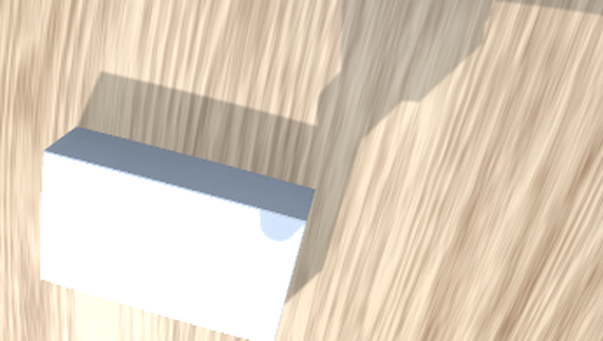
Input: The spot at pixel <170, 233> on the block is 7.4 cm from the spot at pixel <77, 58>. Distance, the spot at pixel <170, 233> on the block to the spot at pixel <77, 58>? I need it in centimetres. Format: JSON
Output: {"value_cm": 7.4}
